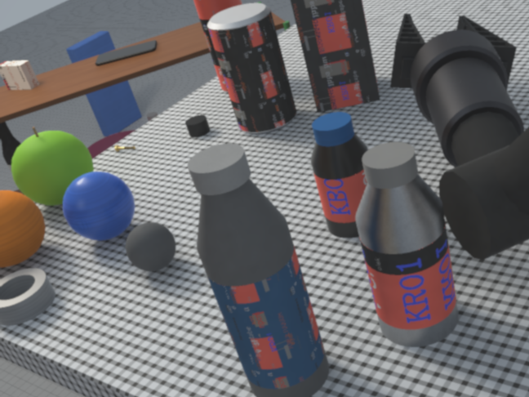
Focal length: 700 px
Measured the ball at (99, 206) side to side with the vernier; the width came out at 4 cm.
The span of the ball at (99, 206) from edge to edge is 4 cm.
